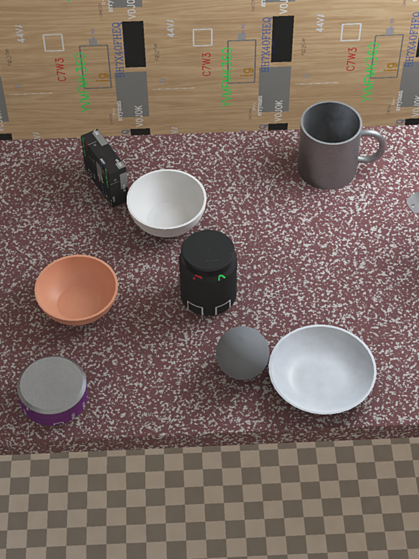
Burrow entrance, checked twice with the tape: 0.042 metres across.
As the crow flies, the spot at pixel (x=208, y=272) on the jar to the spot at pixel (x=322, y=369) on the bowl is 0.19 metres.
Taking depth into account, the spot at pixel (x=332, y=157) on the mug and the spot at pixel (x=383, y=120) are 0.47 metres apart.
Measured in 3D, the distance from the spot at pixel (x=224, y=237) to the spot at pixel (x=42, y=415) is 0.32 metres.
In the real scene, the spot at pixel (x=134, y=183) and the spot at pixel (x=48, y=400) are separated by 0.35 metres, point to point.
